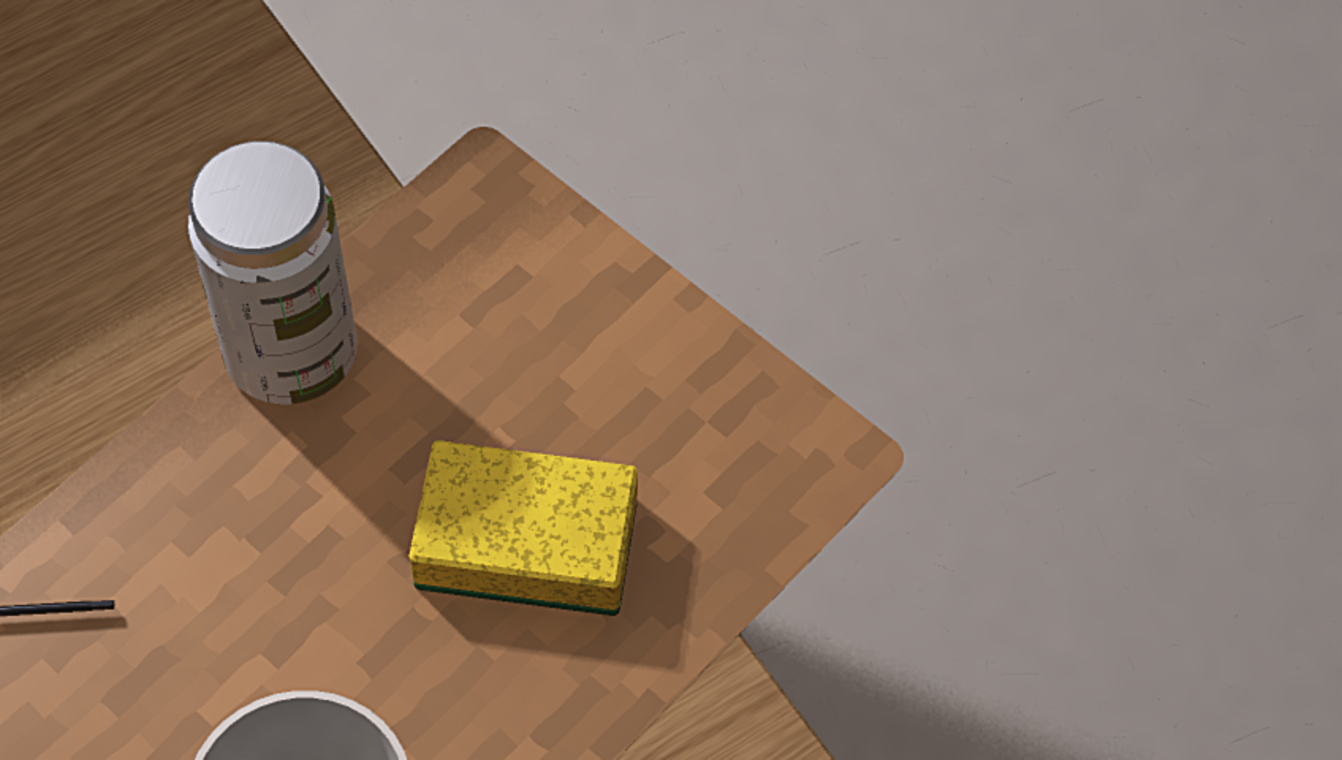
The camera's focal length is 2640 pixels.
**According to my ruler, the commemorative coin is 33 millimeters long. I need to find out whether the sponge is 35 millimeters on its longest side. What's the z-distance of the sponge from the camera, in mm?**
1162

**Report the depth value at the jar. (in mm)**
1126

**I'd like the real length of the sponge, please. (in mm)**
94

